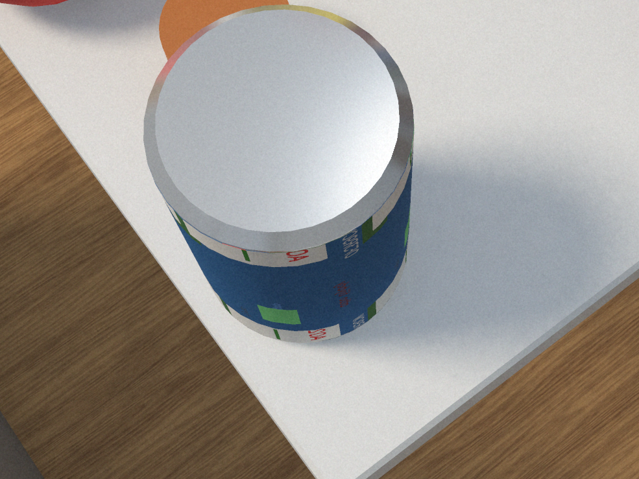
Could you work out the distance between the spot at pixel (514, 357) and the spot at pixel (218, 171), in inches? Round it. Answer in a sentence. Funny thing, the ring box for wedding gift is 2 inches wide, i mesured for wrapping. That's roughly 6 inches.
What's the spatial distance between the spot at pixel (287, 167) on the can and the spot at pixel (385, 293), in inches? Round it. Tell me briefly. Close to 4 inches.
